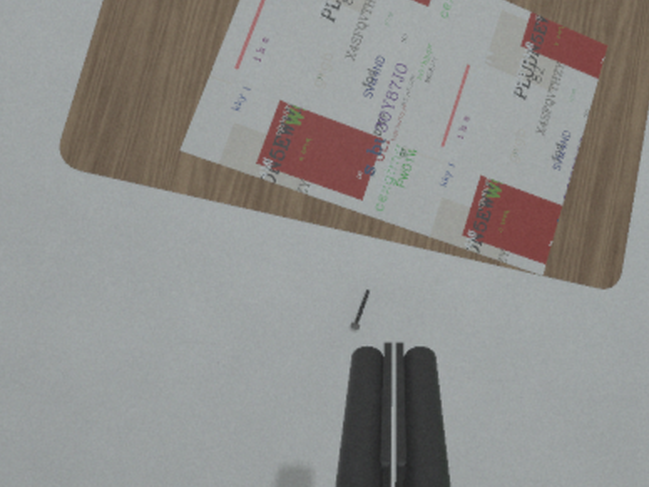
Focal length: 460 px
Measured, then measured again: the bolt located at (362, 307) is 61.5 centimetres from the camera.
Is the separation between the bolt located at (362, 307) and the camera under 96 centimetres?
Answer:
yes
